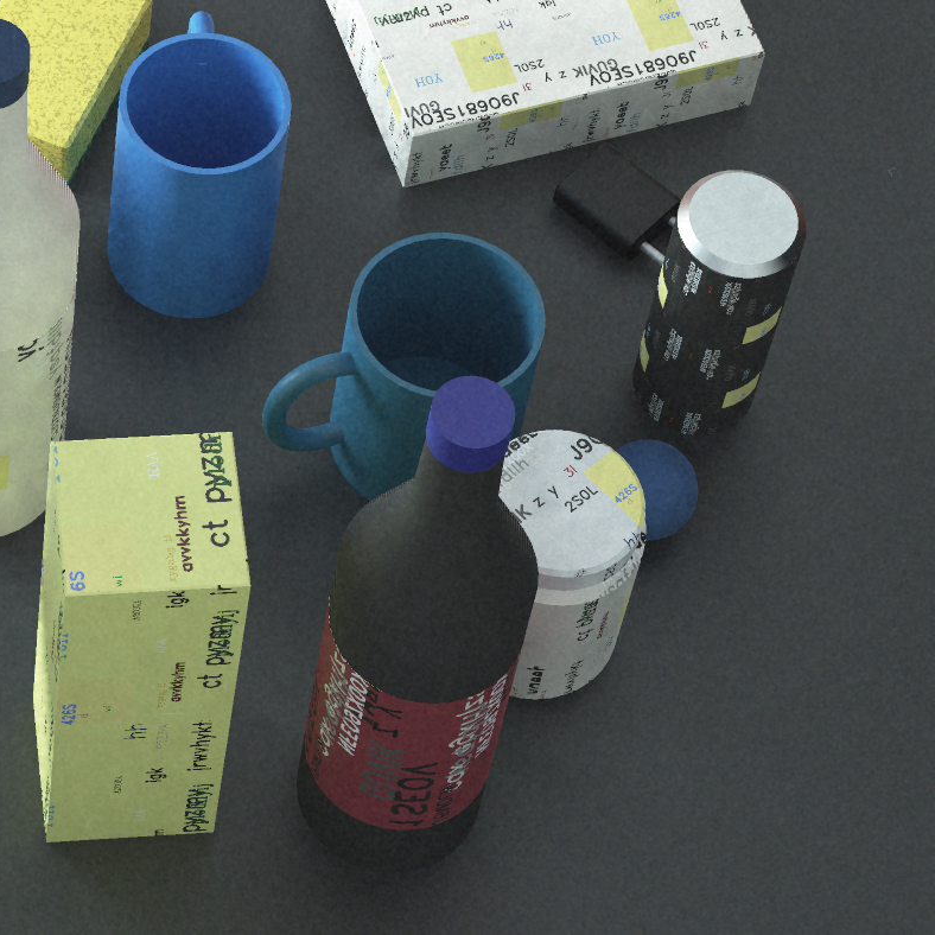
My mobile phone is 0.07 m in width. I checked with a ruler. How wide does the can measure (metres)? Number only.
0.05
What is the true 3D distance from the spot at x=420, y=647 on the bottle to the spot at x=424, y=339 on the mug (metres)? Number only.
0.3
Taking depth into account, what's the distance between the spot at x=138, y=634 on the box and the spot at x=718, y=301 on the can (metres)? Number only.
0.32
